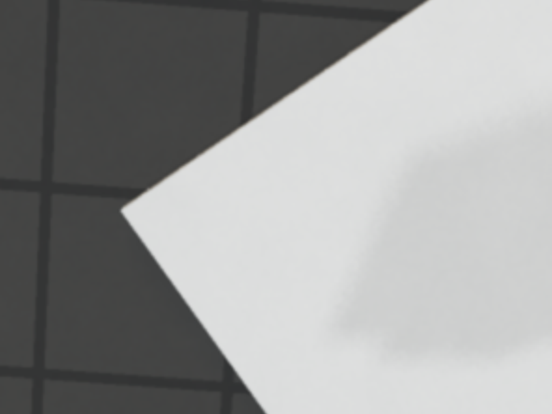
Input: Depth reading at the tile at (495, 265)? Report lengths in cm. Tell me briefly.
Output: About 12.5 centimeters from the camera.
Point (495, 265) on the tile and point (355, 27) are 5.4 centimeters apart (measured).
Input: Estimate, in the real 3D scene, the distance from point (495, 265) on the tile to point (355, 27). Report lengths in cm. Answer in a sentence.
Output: No need to estimate: it's 5.4 centimeters.
